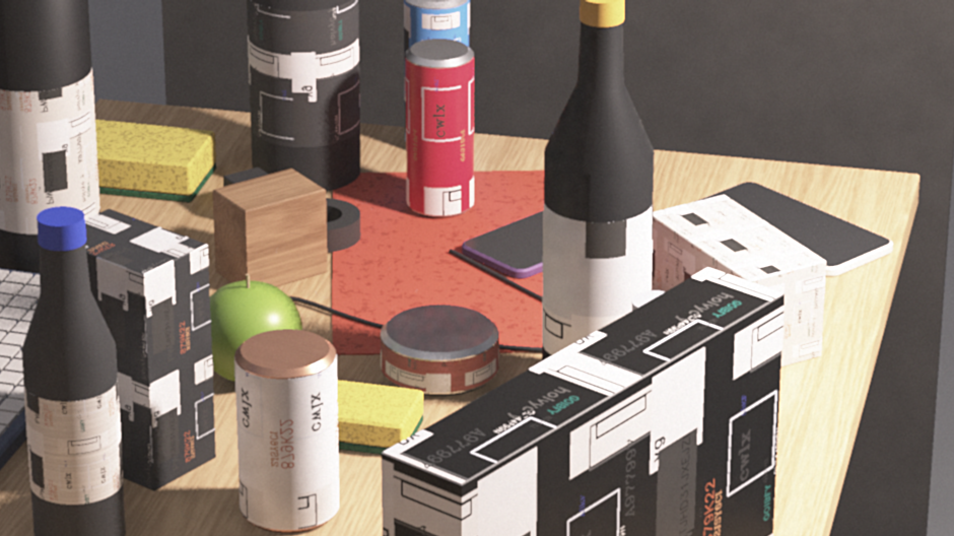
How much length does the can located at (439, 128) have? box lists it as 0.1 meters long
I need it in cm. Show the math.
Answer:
Physical span ~ 10.0 cm (your figure)
No estimate is needed, so the answer is 10.0 cm.
